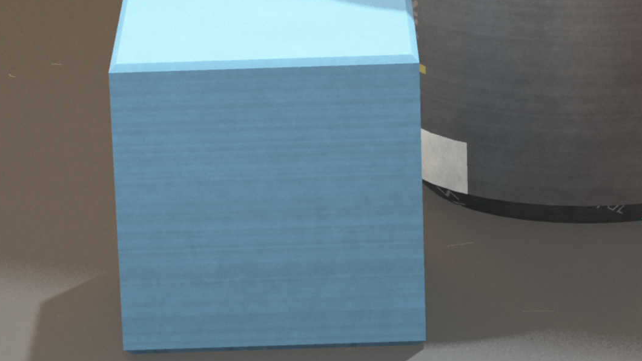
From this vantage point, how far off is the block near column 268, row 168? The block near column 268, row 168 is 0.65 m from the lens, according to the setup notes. 0.65 m
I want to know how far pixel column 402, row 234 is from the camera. approximately 0.654 m
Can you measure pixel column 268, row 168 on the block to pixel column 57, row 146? approximately 0.158 m
